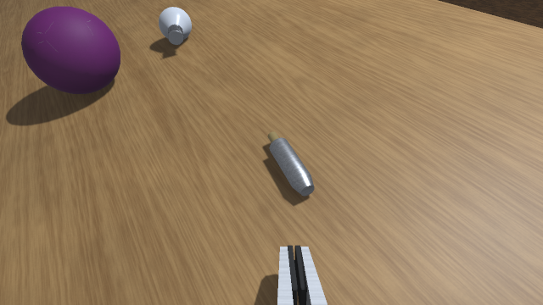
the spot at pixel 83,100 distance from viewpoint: 261 mm
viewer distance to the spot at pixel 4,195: 195 mm
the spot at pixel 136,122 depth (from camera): 226 mm
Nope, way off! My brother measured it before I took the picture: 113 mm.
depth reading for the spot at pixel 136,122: 113 mm
